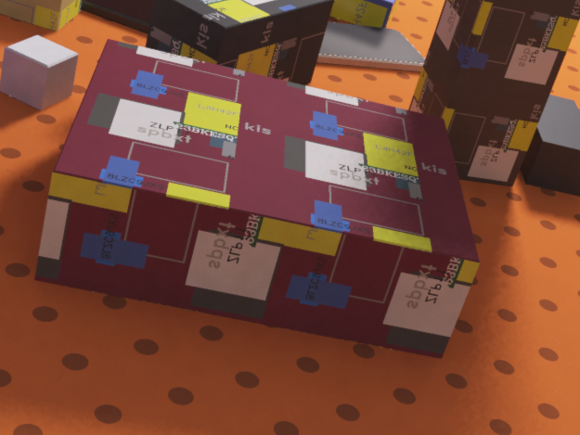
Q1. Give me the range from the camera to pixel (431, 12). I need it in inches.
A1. 40.1 inches

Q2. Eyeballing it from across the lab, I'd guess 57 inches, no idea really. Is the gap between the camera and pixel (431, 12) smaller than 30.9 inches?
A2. no

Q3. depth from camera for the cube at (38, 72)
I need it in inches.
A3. 26.1 inches

